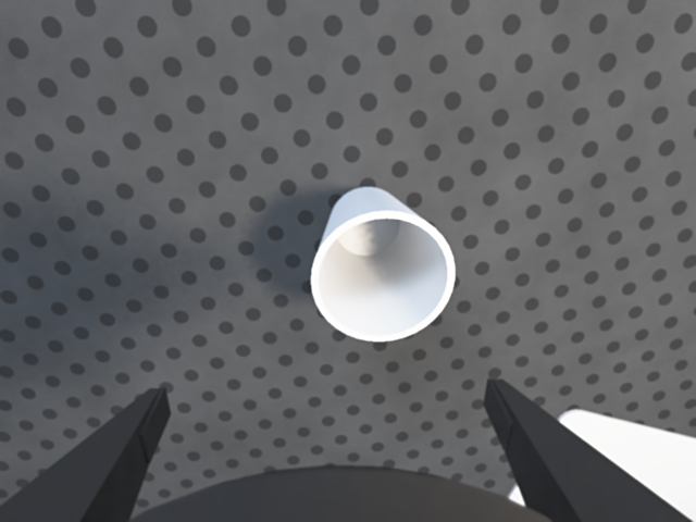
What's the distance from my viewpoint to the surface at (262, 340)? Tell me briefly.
The camera sees the surface at (262, 340) at a depth of 32 centimeters.
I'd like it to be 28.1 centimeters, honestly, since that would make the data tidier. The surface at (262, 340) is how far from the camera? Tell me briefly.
The range from the camera to the surface at (262, 340) is 32 centimeters.
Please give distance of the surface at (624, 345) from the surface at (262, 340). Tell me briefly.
As the crow flies, the surface at (624, 345) to the surface at (262, 340) is 26.9 centimeters.
